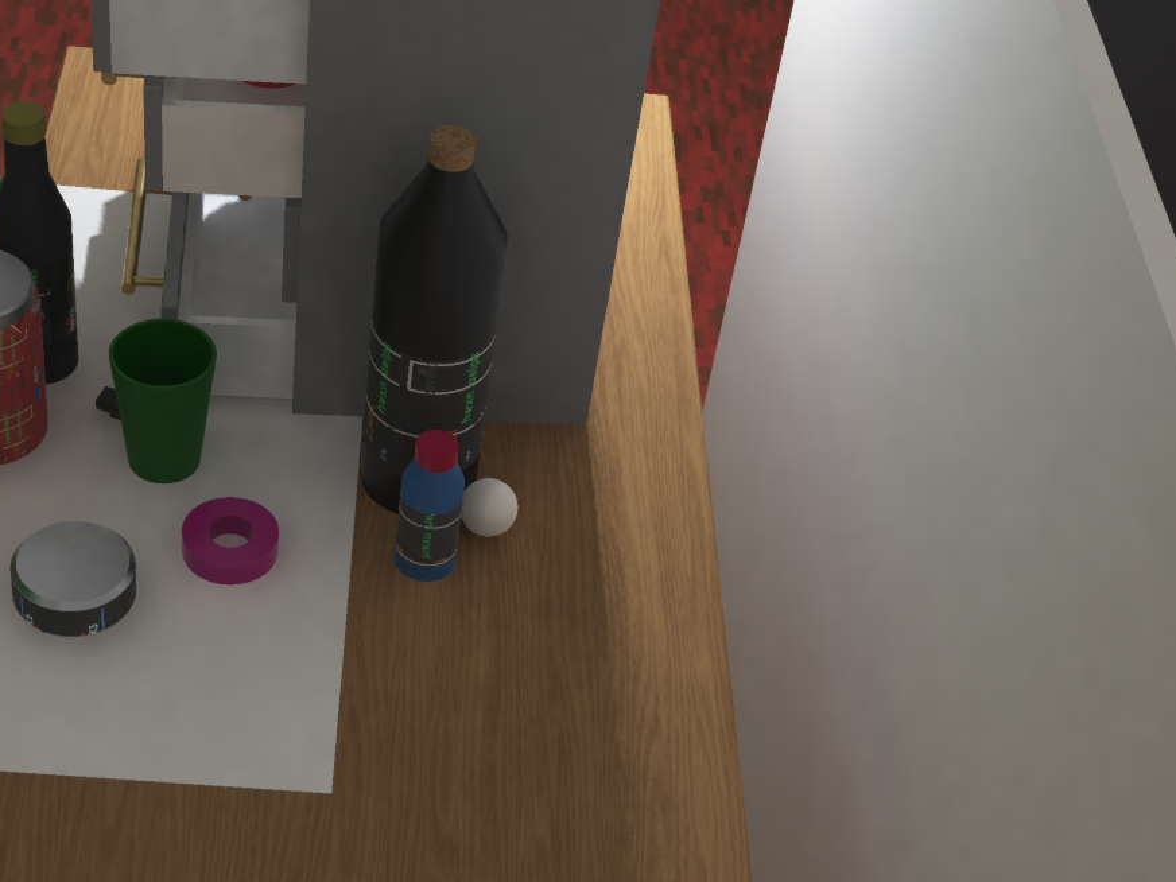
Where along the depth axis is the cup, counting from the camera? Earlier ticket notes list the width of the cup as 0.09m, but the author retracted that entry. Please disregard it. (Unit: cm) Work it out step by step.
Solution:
Actual span ≈ 6.5 cm
Endpoints: (117, 401), (209, 401)
Apparent span = 209 - 117 = 92 px
Focal length ≈ 2140 px
Distance from the camera = focal length × actual span / apparent span = 2140 × 6.5 / 92 = 151.2 cm
